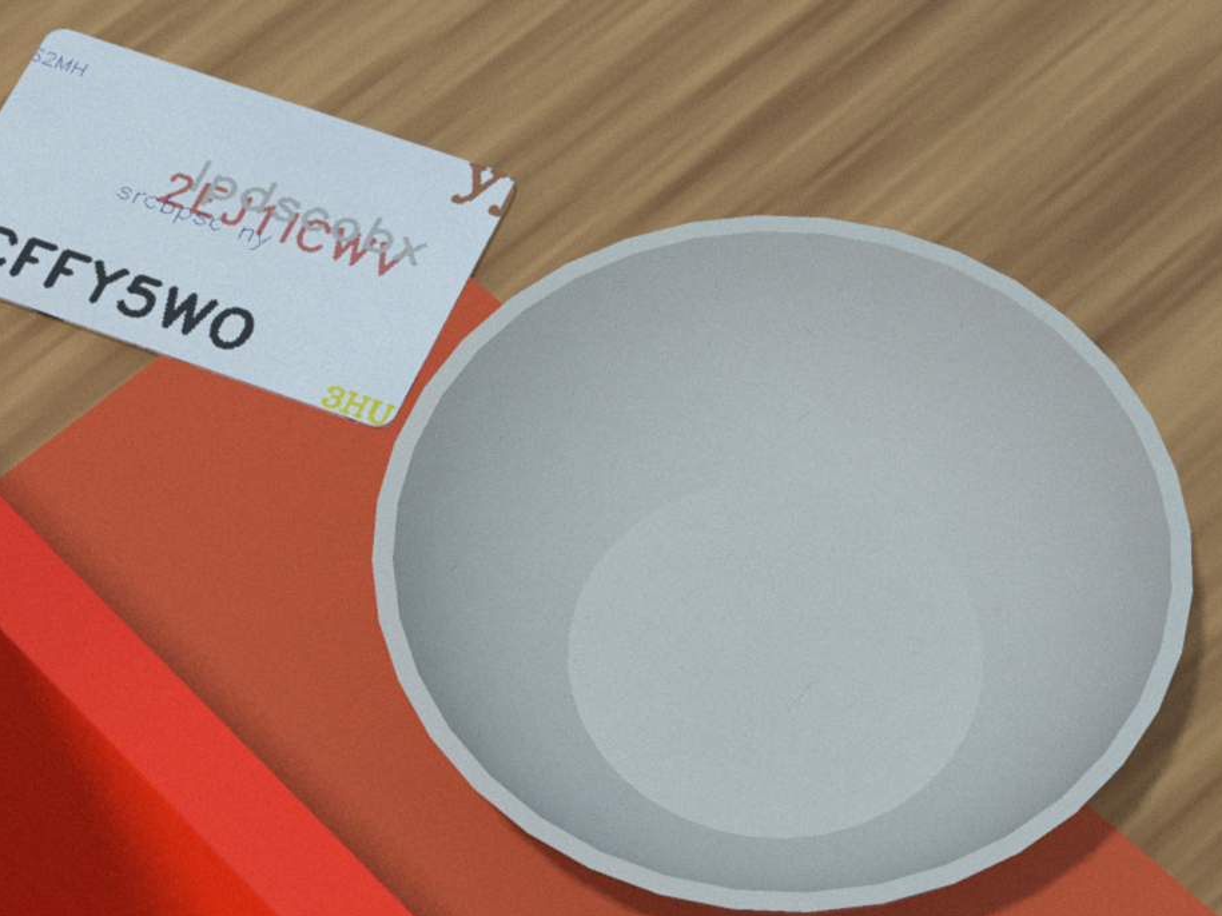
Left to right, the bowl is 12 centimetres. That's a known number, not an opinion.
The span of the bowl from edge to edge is 12 centimetres.
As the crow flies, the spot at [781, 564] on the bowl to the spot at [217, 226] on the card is 11.4 centimetres.
